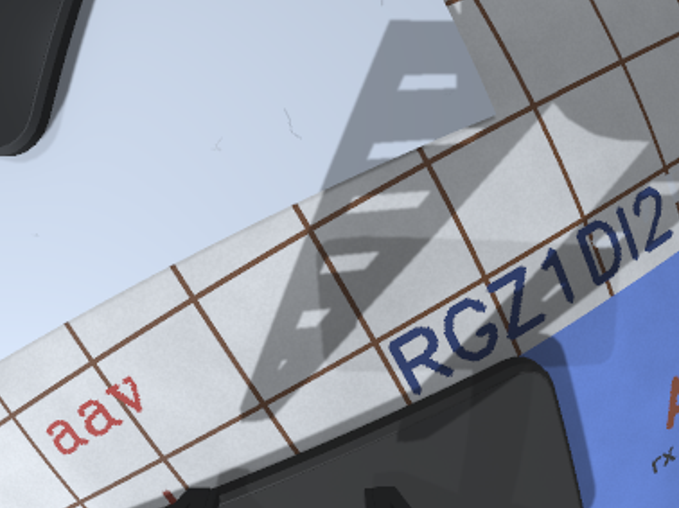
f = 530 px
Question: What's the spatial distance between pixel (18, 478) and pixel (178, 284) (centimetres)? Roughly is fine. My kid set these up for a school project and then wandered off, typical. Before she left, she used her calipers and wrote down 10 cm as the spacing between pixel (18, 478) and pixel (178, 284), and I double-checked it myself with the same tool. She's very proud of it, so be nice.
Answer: 10 cm

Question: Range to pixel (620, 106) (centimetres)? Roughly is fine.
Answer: 16 cm

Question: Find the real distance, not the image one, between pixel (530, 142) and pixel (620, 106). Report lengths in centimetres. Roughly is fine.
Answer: 4 cm

